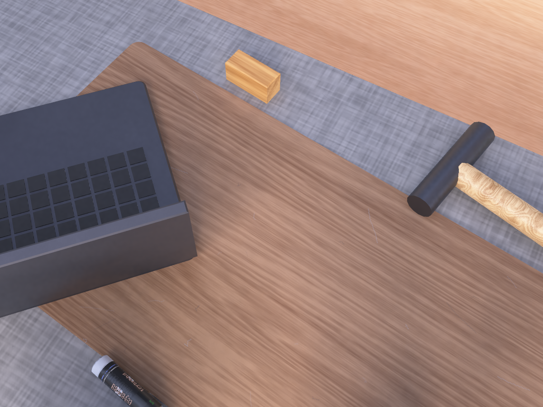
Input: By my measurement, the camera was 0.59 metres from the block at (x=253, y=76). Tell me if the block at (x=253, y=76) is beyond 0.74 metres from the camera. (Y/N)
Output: N
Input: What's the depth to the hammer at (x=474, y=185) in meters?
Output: ~0.54 metres
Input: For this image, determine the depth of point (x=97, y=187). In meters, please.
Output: ~0.54 metres
